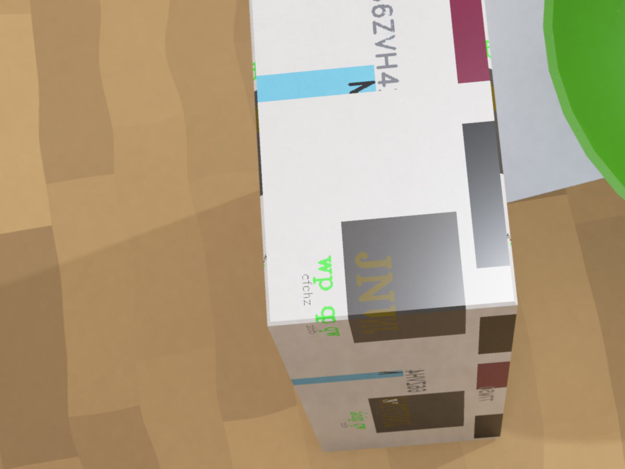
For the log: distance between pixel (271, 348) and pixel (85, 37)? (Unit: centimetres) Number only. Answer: 13.8
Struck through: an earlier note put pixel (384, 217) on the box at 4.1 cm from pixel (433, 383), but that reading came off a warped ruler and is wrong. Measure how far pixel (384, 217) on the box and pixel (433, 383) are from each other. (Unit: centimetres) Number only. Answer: 7.9
